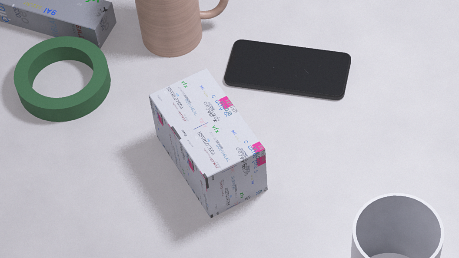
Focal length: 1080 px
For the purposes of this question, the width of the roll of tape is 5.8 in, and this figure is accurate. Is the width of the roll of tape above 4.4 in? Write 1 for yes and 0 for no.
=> 1
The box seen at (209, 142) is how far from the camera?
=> 60.5 in
